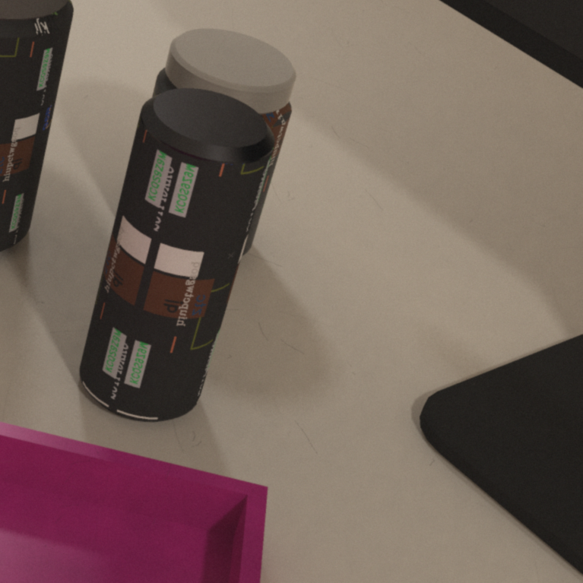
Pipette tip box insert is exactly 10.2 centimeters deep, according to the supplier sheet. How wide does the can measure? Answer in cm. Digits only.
5.2

